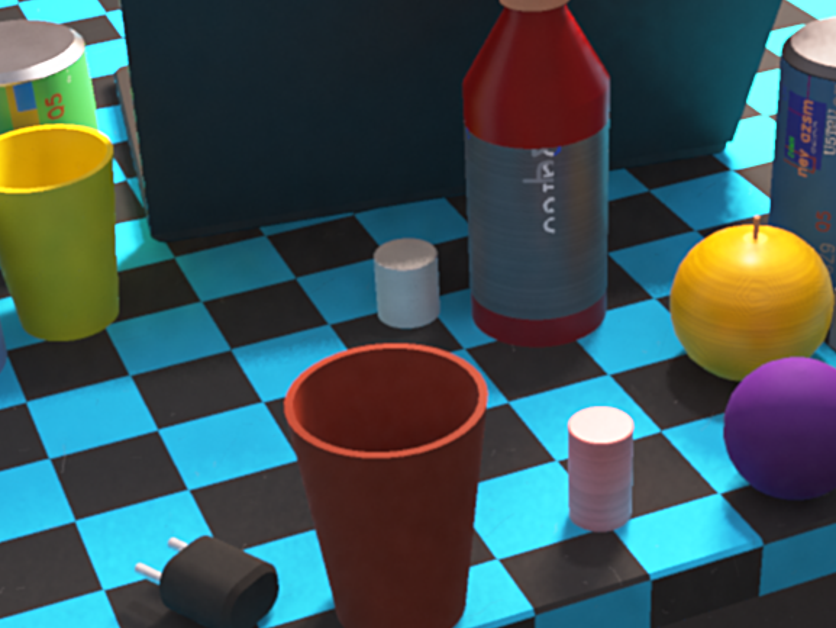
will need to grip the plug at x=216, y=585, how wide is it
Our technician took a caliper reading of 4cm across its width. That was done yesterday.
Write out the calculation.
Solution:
True size ≈ 4.0 cm (given)
So the width is 4.0 cm.
